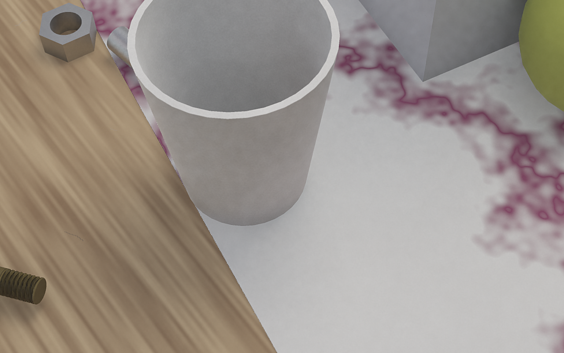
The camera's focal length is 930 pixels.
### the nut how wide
2.9 cm

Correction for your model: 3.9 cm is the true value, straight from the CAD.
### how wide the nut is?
3.9 cm

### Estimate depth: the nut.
65.8 cm

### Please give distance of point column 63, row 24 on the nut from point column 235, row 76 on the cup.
15.8 cm

